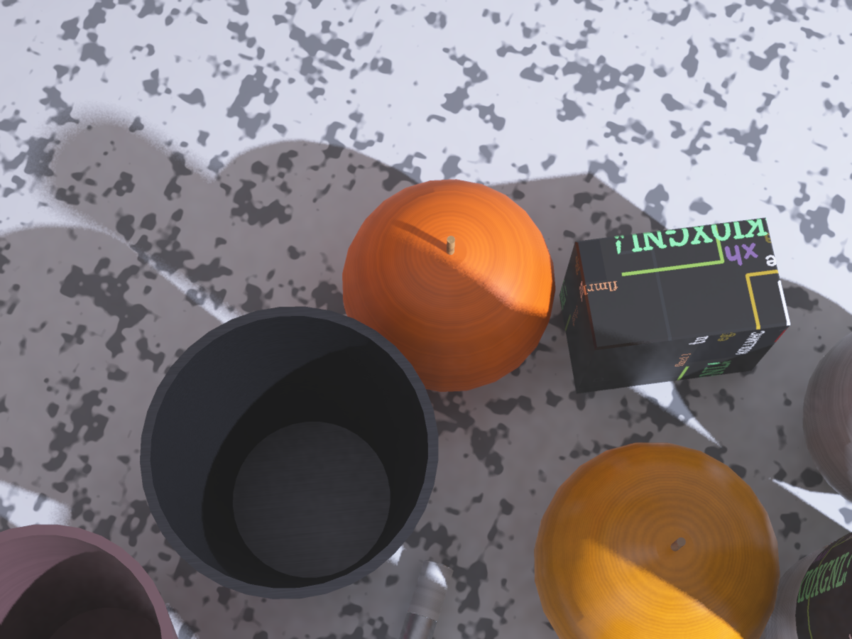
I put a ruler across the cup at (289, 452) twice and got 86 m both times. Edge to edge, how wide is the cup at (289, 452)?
I think there's been a mix-up: it looks like 86 millimetres, not 86 m.
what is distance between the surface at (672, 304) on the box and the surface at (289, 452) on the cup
141 millimetres
